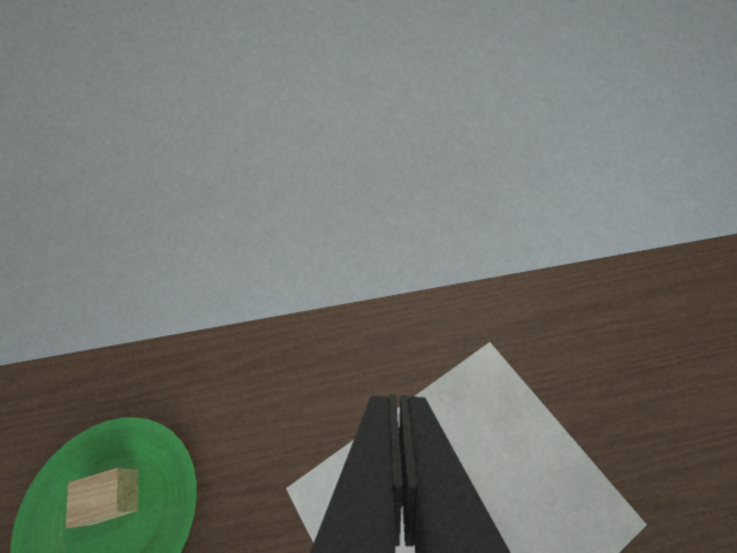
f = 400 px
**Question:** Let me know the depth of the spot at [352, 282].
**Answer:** About 126.8 cm

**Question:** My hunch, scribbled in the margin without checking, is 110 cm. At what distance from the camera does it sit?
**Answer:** About 126.8 cm

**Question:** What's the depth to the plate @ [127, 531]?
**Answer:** About 37.3 cm

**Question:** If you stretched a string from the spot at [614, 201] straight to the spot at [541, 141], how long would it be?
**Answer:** About 35 cm

